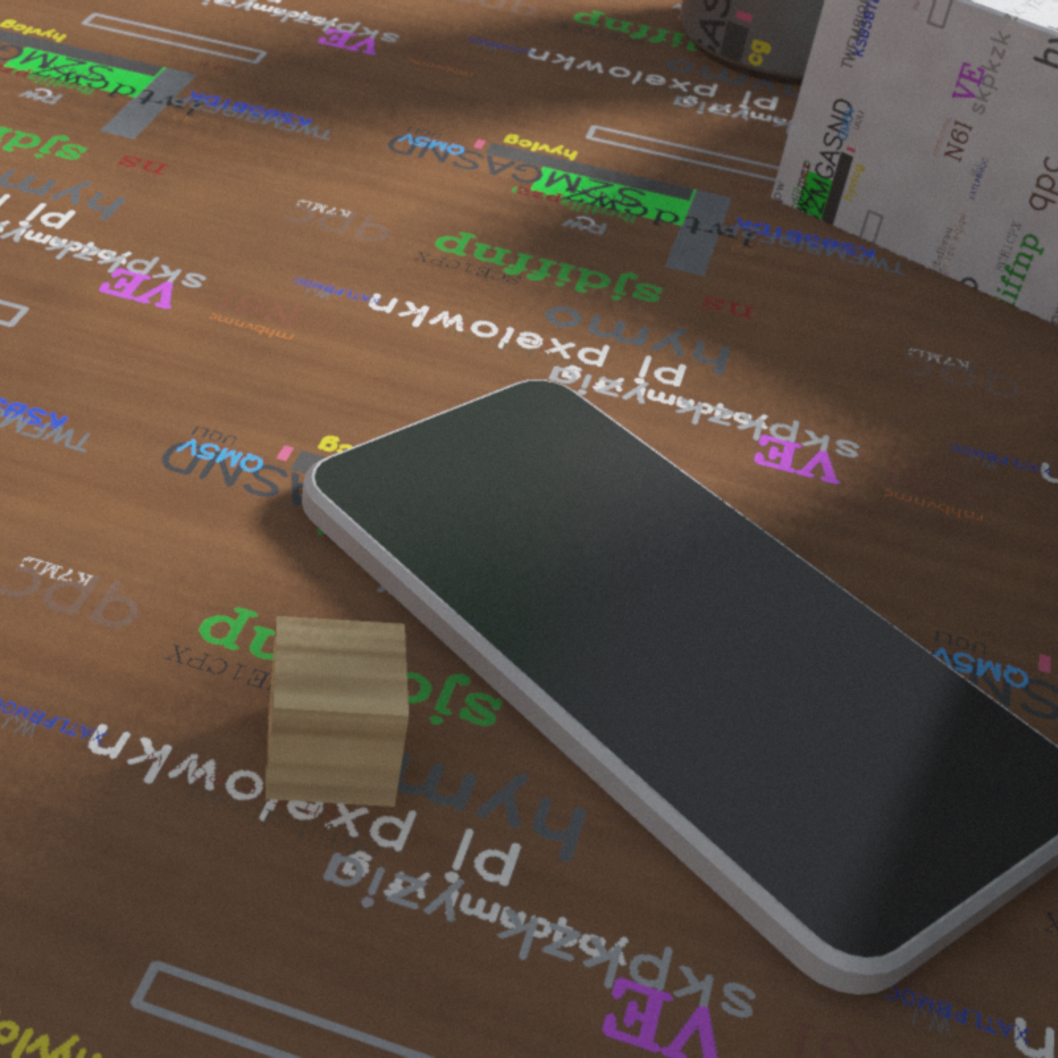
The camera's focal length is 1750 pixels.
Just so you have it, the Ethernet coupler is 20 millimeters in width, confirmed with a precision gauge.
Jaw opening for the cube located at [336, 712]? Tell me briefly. 22 millimeters wide.
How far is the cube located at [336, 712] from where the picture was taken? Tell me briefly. Roughly 281 millimeters from the viewpoint.
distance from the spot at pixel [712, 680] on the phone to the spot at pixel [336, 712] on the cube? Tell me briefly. Close to 75 millimeters.
